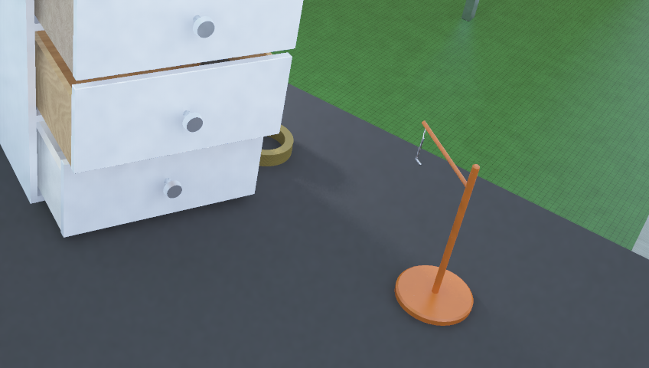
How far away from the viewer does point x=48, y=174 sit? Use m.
1.39 meters
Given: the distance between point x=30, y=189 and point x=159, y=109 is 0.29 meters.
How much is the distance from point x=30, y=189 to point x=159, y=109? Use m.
0.29 meters
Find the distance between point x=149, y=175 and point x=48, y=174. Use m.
0.15 meters
